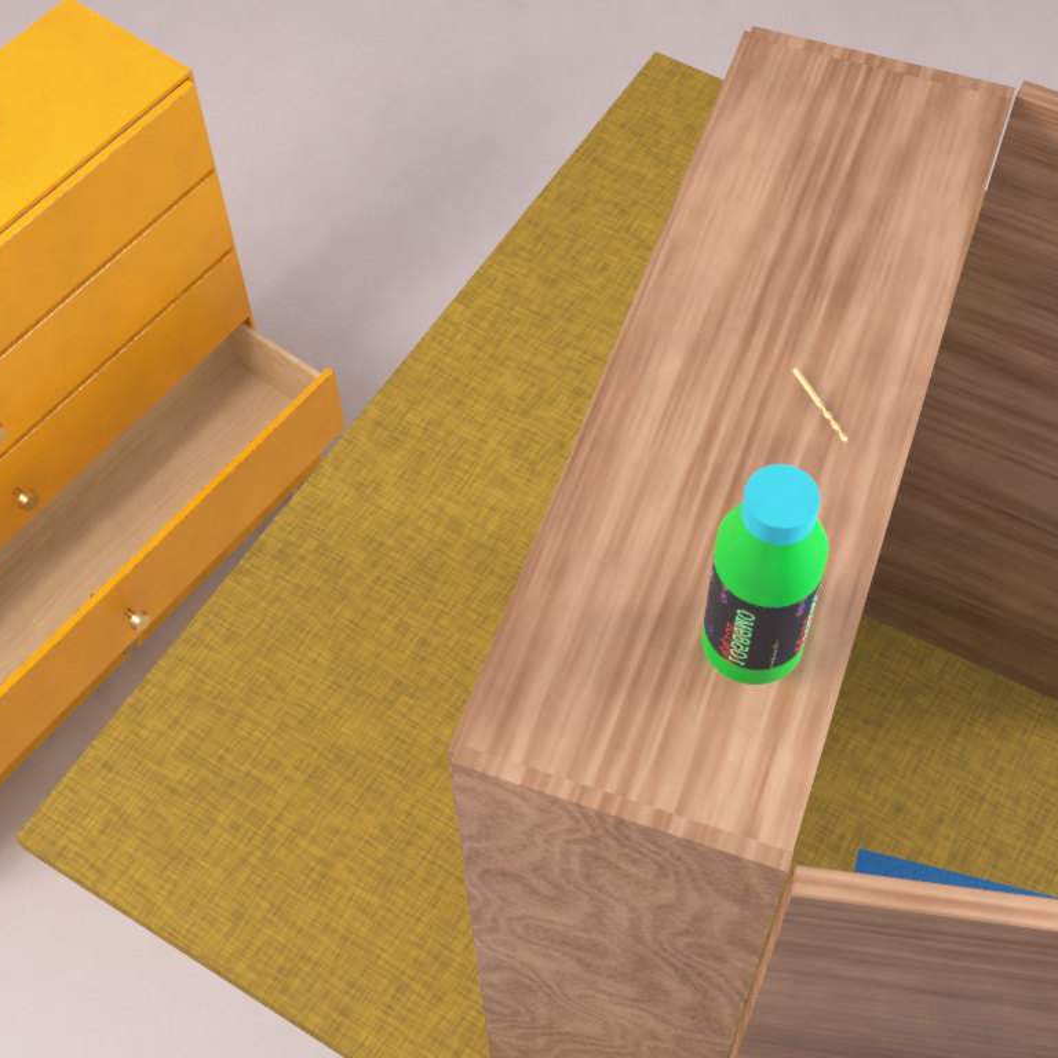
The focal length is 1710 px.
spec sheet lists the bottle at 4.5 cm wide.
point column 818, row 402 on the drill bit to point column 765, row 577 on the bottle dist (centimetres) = 18.2
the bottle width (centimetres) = 4.5
